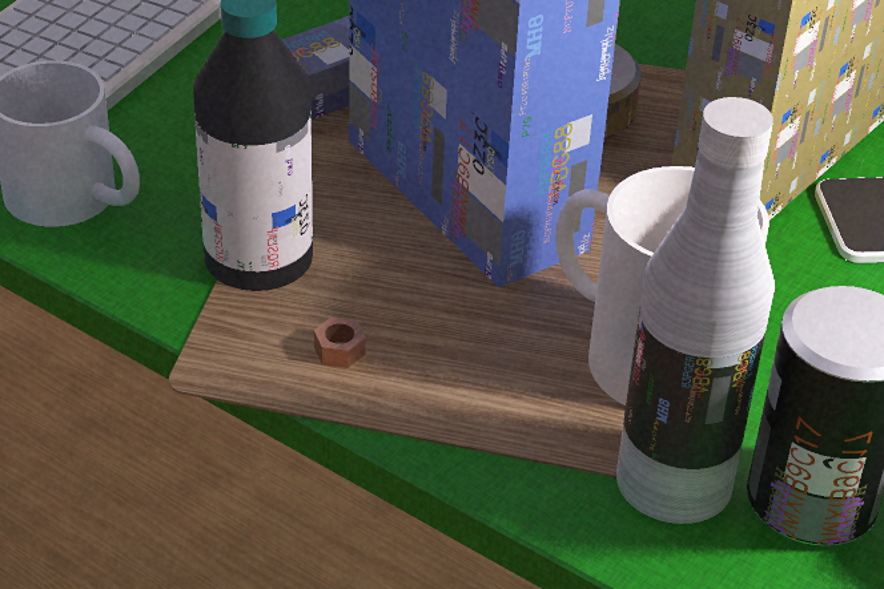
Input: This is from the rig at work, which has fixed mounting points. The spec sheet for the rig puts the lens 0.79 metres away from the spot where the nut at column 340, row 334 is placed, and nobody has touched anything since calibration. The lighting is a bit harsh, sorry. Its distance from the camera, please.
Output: 0.79 metres.
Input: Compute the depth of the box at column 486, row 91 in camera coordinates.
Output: 0.768 metres.
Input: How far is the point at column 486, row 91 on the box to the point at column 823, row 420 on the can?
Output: 0.209 metres.
